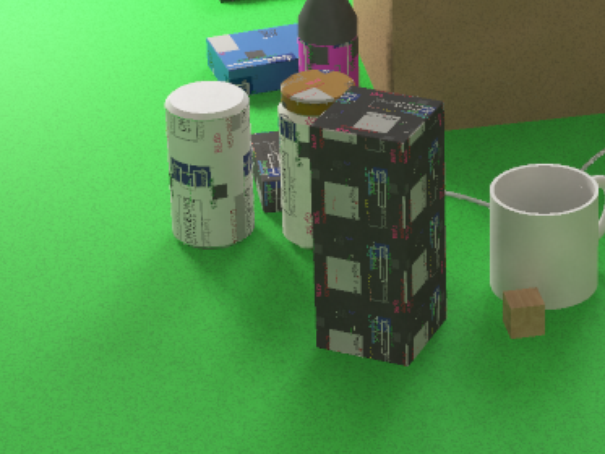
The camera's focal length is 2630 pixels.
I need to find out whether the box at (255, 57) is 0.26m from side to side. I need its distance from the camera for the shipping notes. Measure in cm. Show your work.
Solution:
Physical size ≈ 7.8 cm
Endpoints: (212, 69), (297, 55)
Size in pixels = √((297 − 212)² + (69 − 55)²) = 86 px
Distance = focal length × physical size ÷ size in pixels = 2630 × 7.8 ÷ 86 = 238.5 cm
